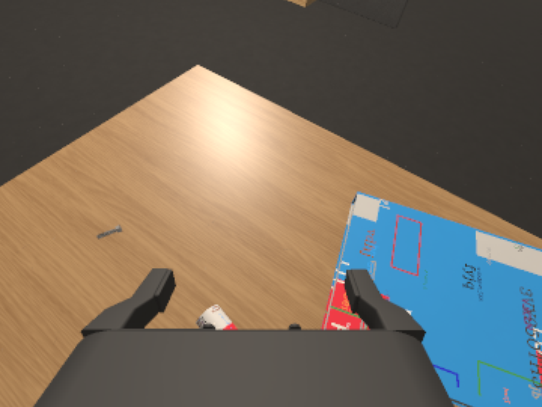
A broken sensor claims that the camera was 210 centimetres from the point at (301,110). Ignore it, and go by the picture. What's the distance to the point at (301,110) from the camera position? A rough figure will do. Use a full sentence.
The camera is separated from the point at (301,110) by 157 centimetres.
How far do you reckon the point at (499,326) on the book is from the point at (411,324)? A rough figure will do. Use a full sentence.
A straight line from the point at (499,326) on the book to the point at (411,324) would be 16 centimetres long.
